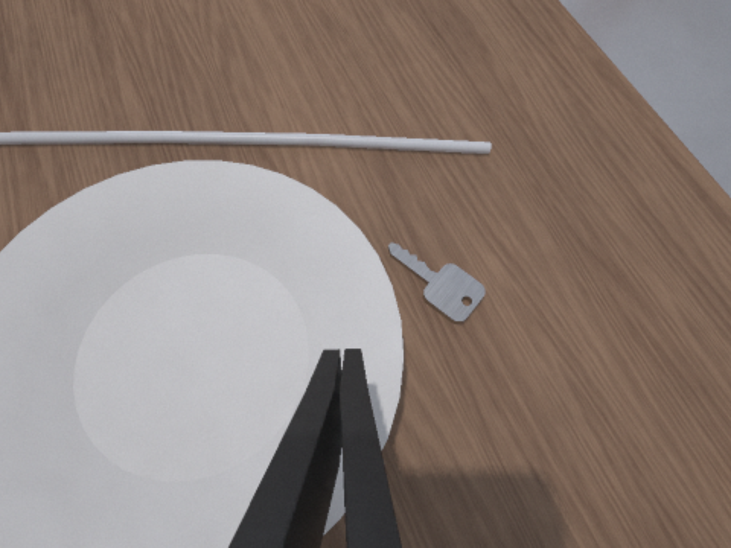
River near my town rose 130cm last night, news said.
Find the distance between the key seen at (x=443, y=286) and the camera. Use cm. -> Around 17.1 cm
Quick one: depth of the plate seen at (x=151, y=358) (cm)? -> Around 15.5 cm
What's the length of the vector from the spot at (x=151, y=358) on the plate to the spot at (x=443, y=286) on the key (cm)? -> Around 10.8 cm
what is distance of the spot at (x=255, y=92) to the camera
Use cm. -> Around 21.1 cm
